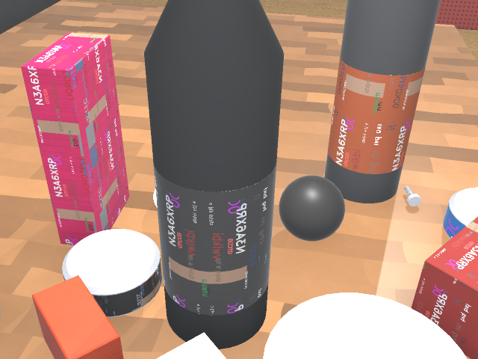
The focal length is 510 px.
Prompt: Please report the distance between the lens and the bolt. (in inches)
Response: 22.7

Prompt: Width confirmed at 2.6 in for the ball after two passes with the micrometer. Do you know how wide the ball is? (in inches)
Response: 2.6

